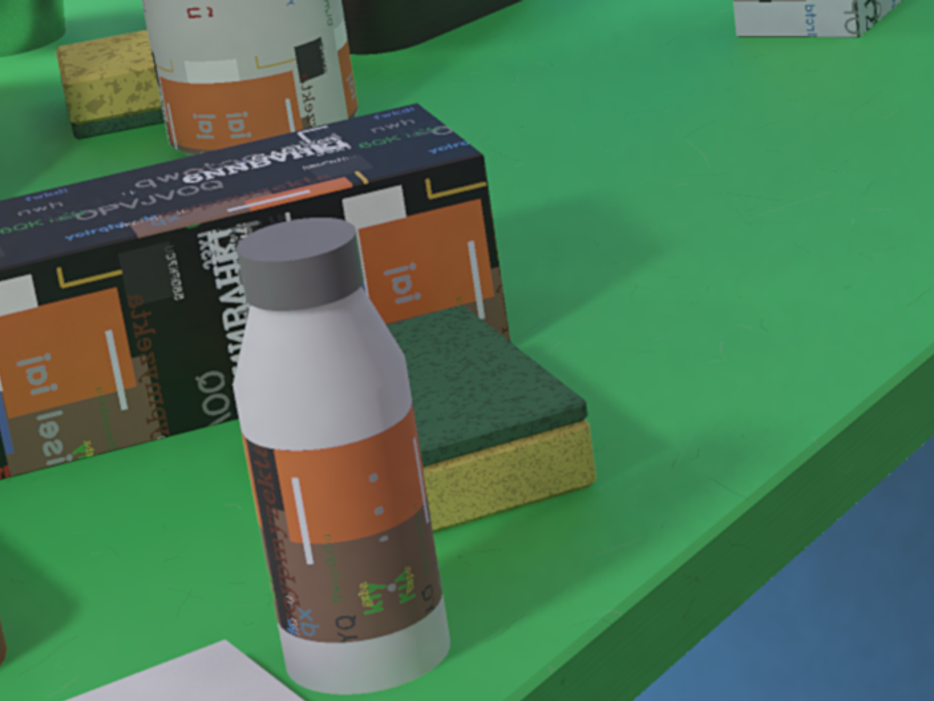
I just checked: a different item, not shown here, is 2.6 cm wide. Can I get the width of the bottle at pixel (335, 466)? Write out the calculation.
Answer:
Distance: about 72.1 cm
Opposite edges: (249, 470), (418, 441)
Apparent span = sqrt((418 - 249)^2 + (470 - 441)^2) = 171 px
Focal length: about 2860 px
Physical span = distance * apparent span / focal length = 72.1 * 171 / 2860 = 4.3 cm
